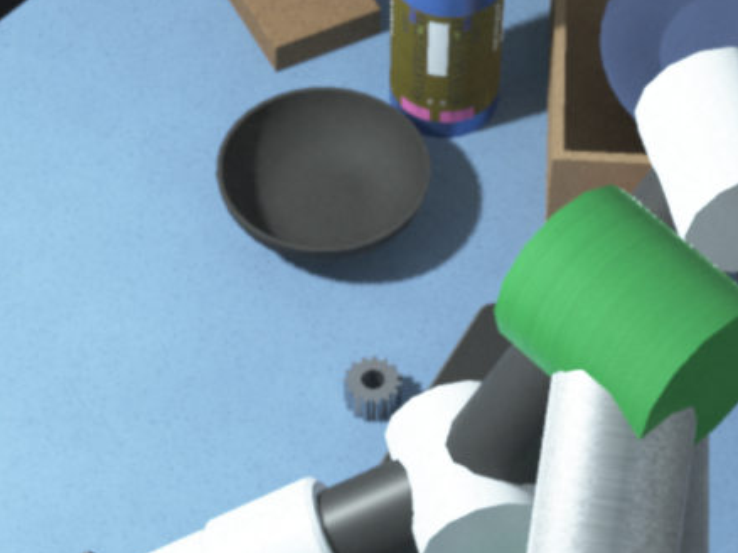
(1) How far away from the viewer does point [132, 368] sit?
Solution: That's 1.678 m.
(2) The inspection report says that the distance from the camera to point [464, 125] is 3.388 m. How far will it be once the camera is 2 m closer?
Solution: It works out to 1.388 m.
